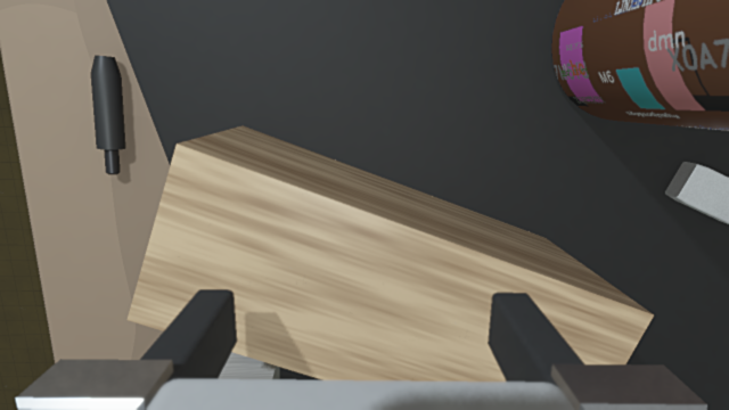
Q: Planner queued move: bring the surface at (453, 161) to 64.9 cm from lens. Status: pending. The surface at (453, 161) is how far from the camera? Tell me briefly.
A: Around 19.5 cm.
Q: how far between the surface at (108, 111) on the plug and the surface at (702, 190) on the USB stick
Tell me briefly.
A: Just about 25.5 cm.
